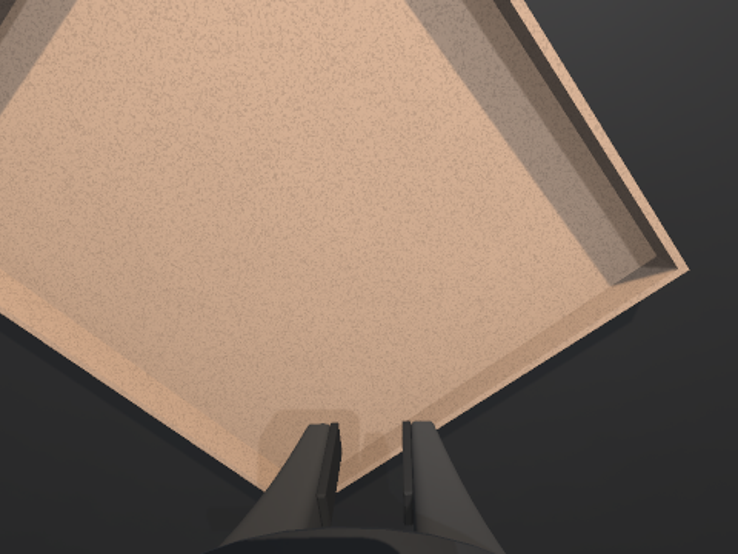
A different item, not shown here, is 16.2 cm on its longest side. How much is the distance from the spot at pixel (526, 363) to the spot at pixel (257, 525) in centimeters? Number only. 15.2
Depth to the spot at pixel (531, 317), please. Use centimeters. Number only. 19.8
